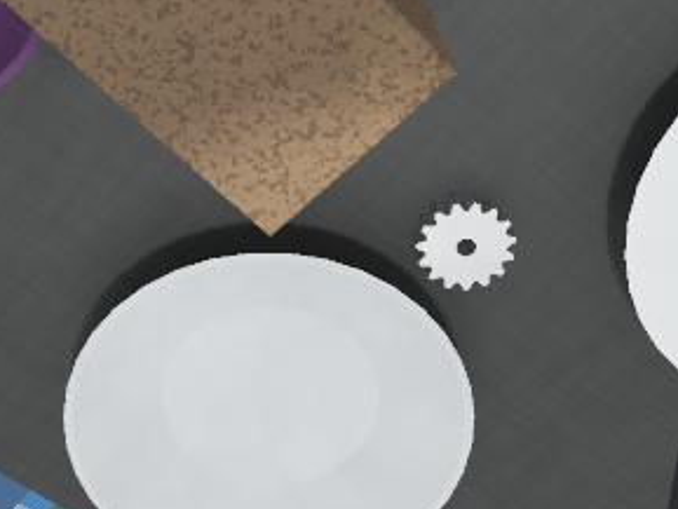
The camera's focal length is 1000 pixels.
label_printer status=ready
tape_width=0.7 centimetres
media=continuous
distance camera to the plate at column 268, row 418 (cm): 38
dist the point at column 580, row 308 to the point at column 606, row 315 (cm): 1
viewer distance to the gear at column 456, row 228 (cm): 33.8
